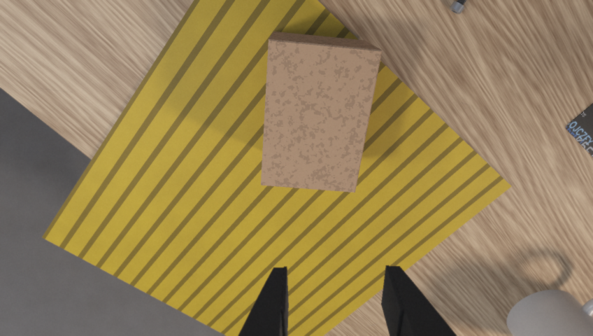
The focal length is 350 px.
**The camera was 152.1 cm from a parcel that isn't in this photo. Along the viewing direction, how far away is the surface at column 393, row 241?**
About 35.4 cm

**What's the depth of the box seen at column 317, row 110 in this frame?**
About 23 cm

